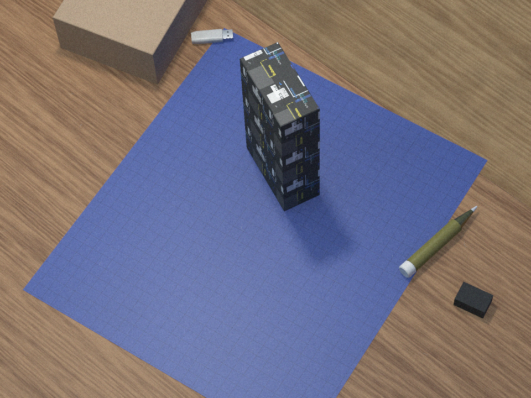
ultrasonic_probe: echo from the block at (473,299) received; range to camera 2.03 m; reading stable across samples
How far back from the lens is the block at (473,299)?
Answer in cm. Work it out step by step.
Distance = 203.0 cm (given)
There's nothing to calculate: the depth is 203.0 cm.
